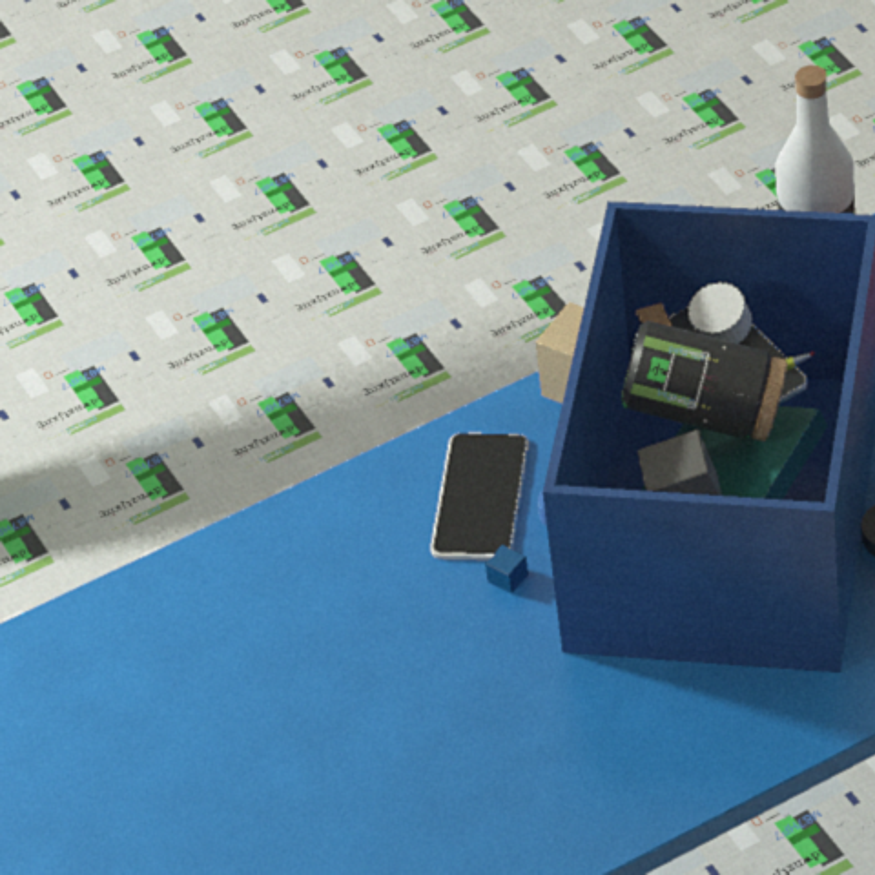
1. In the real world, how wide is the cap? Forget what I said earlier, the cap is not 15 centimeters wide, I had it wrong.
6 centimeters
